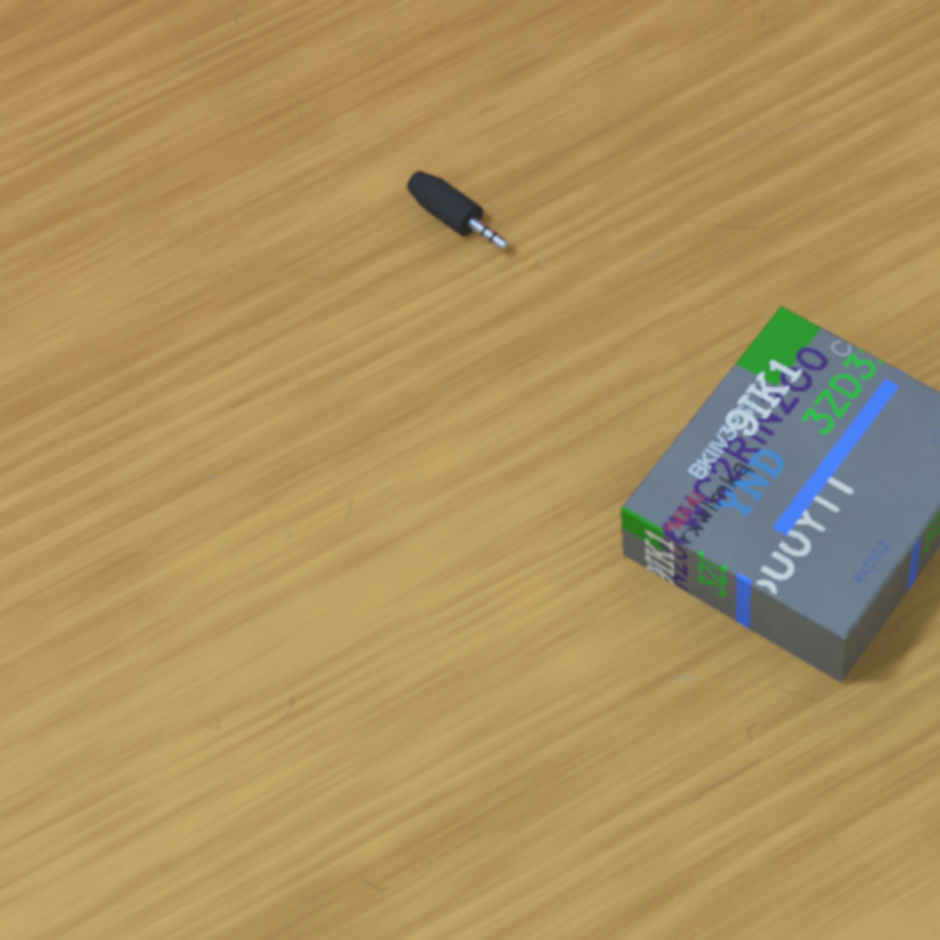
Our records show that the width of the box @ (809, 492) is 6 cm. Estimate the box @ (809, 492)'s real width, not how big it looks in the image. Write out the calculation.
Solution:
True size = 6.0 cm (as stated)
So the width is 6.0 cm.
